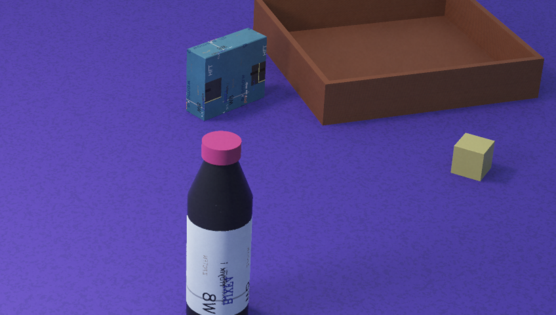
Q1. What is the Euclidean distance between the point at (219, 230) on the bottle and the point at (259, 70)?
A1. approx. 41.3 cm

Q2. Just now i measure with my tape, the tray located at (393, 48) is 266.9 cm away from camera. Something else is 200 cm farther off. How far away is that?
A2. 466.9 cm

